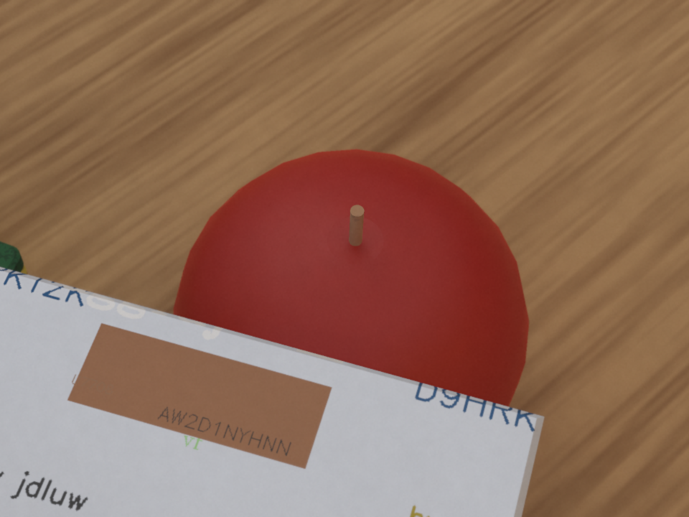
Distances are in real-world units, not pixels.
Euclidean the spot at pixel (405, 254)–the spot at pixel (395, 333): 0.6 inches
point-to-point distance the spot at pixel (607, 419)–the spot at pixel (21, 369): 7.4 inches
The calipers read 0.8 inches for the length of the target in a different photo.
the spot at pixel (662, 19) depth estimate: 14.1 inches
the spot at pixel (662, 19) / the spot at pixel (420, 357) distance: 6.6 inches
